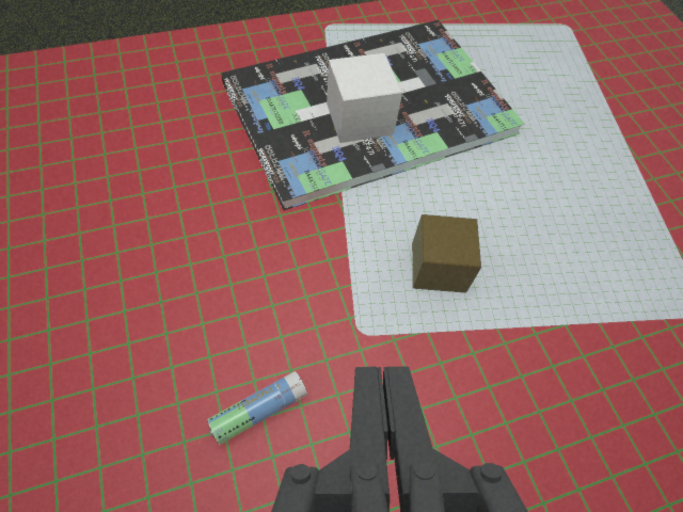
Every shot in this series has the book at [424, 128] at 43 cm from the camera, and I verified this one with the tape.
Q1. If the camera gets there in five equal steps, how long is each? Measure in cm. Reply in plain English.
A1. That would be 8.6 cm.

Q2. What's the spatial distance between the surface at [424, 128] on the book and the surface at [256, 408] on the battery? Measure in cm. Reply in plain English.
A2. The direct distance between the surface at [424, 128] on the book and the surface at [256, 408] on the battery works out to 26.1 cm.

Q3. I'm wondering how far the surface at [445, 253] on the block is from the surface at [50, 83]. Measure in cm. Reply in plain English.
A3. Measured in 3D, the distance from the surface at [445, 253] on the block to the surface at [50, 83] is 36.9 cm.

